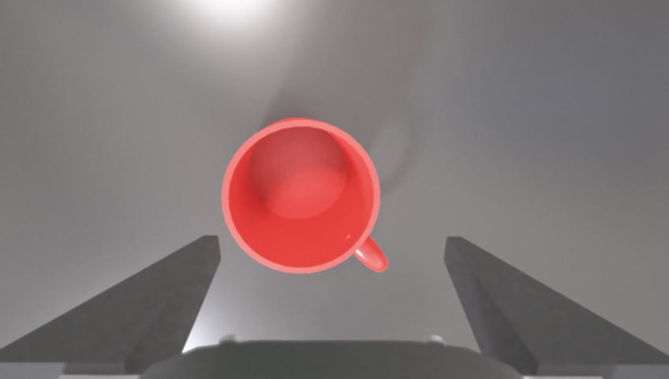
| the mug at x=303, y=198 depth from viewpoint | 28 cm. |
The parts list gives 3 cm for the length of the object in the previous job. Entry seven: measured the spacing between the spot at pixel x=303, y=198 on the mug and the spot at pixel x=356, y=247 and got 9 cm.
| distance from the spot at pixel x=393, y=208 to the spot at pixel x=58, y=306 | 25 cm. |
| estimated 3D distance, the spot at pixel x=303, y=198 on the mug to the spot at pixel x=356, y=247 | 9 cm. |
